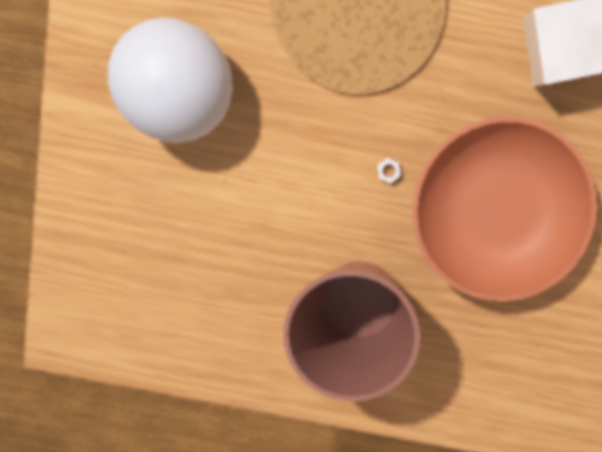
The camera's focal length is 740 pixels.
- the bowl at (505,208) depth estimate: 45.9 centimeters.
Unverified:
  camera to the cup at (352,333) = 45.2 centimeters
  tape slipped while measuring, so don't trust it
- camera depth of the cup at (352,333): 48.4 centimeters.
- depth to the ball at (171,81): 41.3 centimeters.
